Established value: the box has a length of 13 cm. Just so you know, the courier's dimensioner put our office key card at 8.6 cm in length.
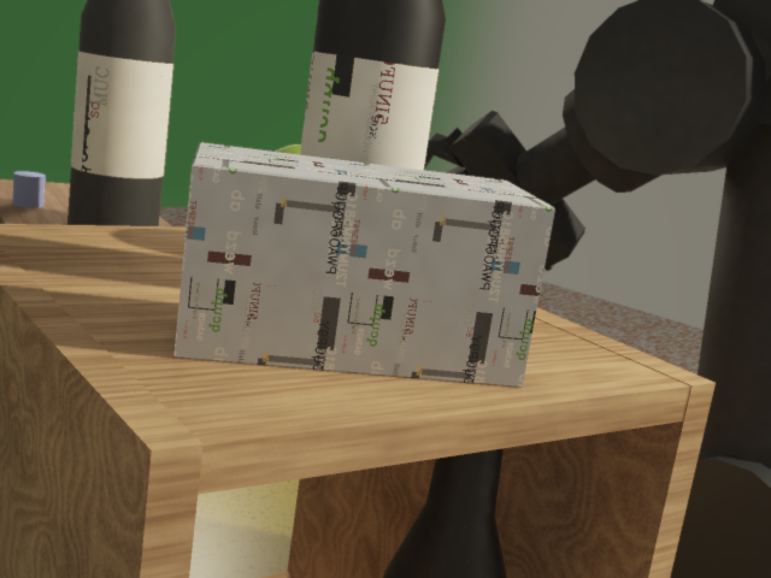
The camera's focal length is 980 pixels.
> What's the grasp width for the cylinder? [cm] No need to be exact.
Around 2 cm
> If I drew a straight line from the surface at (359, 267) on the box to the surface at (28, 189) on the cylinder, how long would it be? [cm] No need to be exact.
Around 40 cm
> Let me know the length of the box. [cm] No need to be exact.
13 cm
